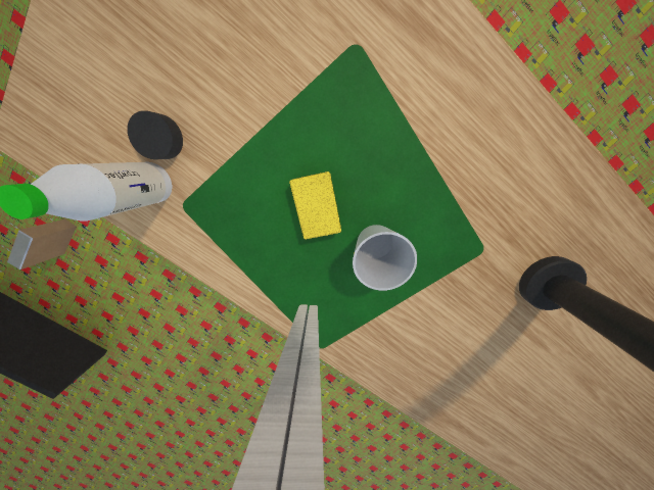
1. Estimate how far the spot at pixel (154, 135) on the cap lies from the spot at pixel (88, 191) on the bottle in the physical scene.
120 mm
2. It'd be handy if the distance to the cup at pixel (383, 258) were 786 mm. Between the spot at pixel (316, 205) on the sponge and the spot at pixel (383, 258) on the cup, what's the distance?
139 mm
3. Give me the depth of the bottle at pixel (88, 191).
253 mm
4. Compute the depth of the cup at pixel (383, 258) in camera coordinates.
393 mm
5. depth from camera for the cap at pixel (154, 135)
329 mm
